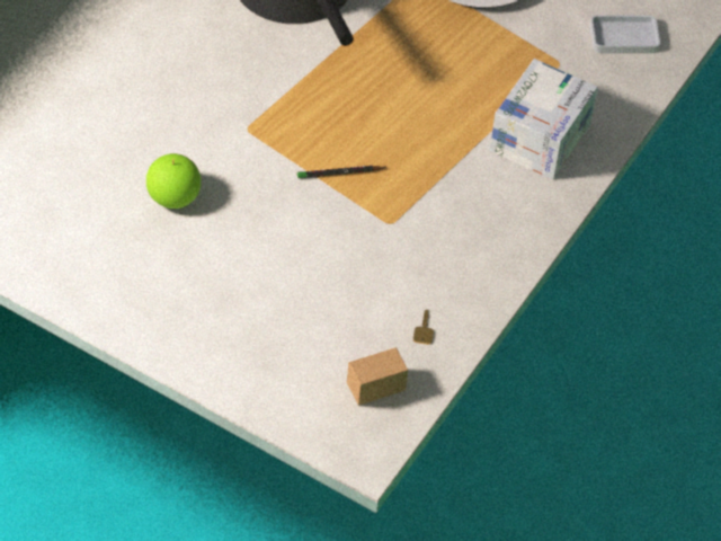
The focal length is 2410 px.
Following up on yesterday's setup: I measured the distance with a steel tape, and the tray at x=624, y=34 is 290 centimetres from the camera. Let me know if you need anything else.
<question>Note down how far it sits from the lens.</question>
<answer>290 centimetres</answer>
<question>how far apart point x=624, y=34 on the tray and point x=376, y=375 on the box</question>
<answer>roughly 62 centimetres</answer>
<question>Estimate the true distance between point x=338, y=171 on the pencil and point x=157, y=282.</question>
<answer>roughly 25 centimetres</answer>
